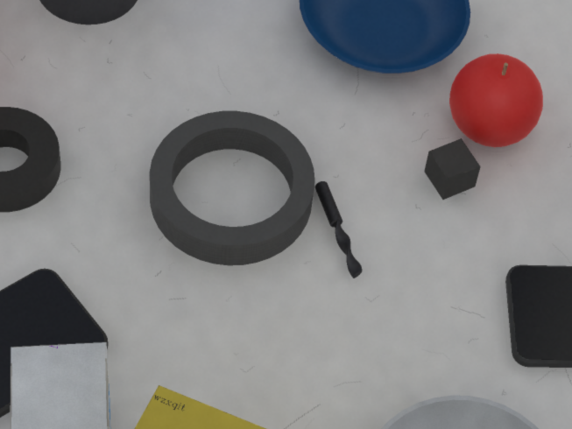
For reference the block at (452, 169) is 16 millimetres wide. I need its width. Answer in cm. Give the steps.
Real size = 1.6 cm (from the question)
No estimate is needed, so the answer is 1.6 cm.
